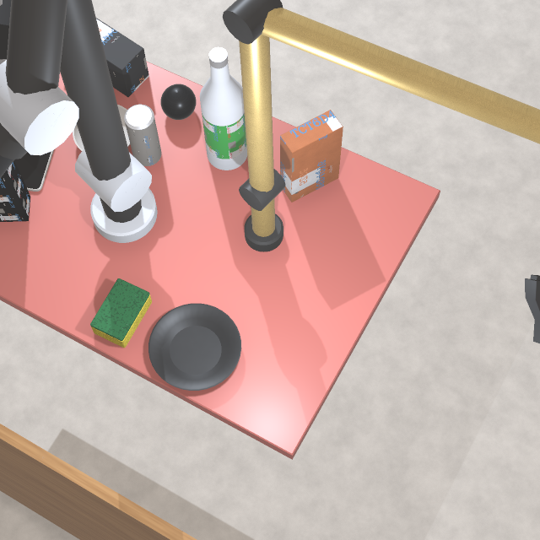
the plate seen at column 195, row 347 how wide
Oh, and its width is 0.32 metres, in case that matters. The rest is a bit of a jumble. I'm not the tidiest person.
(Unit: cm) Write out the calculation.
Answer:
True span = 32.0 cm (your figure)
Answer: 32.0 cm
